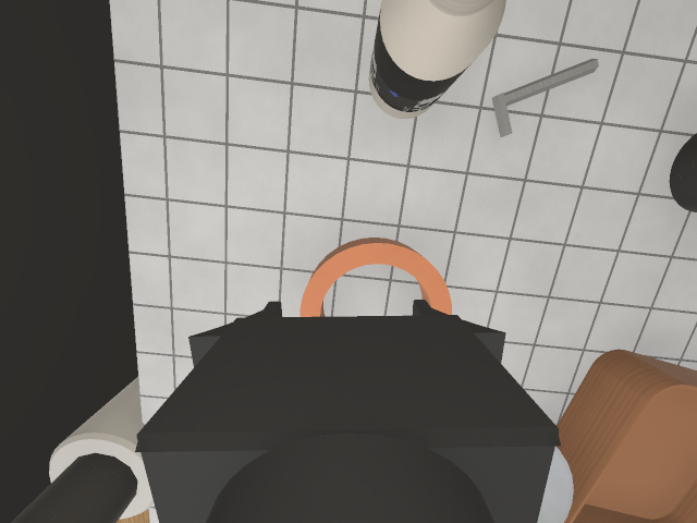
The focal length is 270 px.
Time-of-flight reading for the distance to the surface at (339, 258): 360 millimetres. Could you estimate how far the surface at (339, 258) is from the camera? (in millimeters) No need to estimate: it's 360 millimetres.
